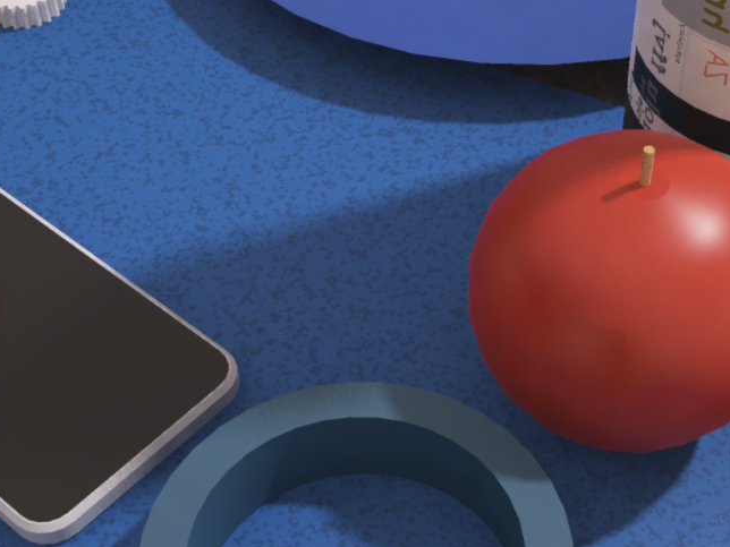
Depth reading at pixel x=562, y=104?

about 18 inches

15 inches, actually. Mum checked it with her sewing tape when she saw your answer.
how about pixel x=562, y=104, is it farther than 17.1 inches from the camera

no

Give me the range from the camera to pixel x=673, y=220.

about 10.5 inches

